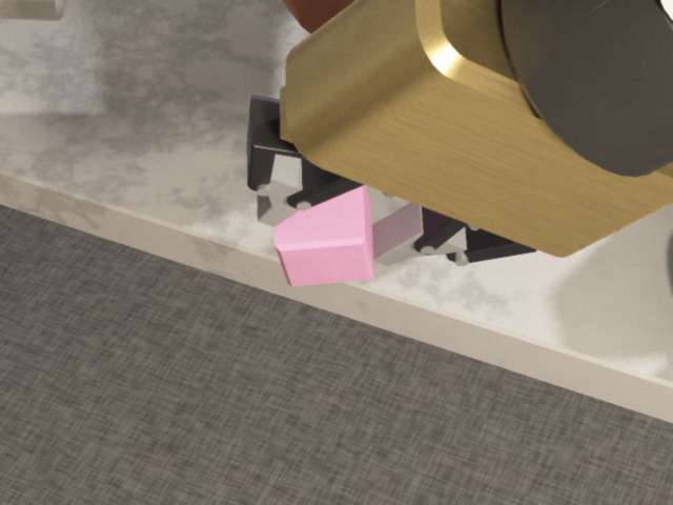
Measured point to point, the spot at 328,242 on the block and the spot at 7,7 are 16 inches apart.
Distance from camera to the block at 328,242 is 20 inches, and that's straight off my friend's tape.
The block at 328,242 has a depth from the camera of 20 inches.
